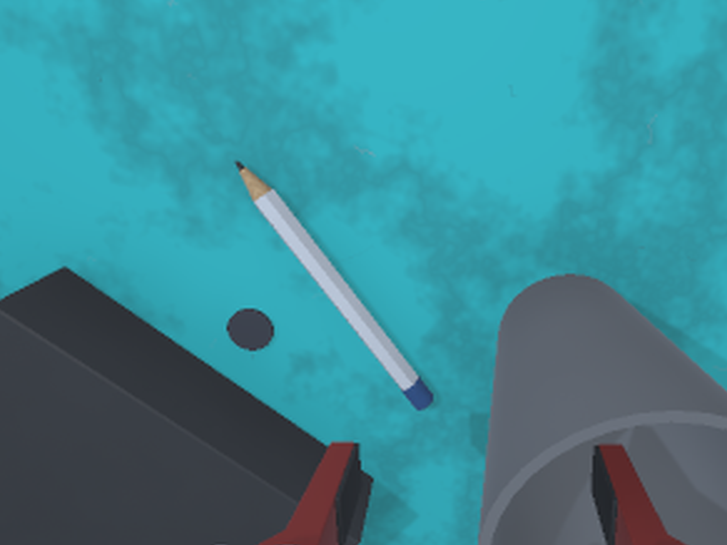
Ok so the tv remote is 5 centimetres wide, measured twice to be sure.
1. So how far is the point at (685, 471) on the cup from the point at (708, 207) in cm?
~10.2 centimetres
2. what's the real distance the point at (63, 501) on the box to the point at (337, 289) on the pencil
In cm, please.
~13.4 centimetres
